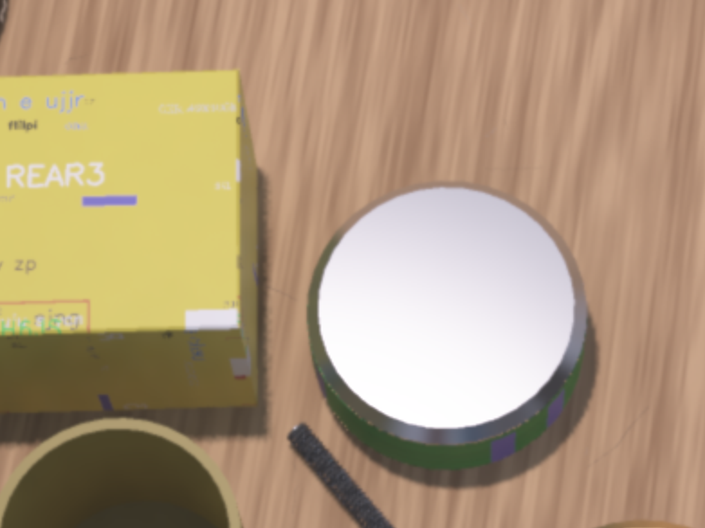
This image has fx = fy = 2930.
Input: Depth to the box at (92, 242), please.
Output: 85.2 centimetres.
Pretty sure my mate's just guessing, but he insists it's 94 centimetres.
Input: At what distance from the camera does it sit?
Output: The depth is 85.2 centimetres.
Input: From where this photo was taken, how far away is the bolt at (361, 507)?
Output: 88.7 centimetres from the camera.
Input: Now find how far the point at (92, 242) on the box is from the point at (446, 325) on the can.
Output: They're about 11 centimetres apart.
